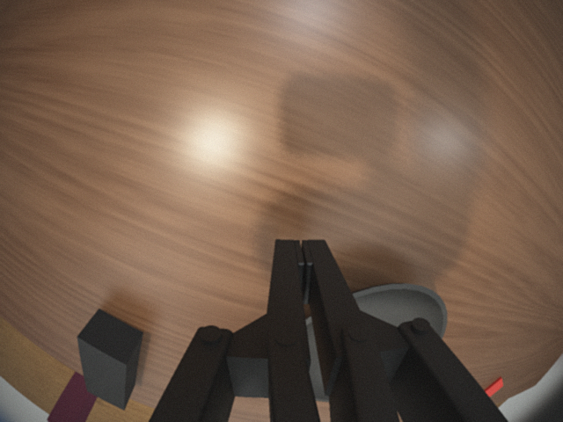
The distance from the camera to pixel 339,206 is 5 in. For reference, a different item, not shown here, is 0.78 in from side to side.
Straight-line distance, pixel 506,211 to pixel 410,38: 6 in.
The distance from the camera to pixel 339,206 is 5 in.
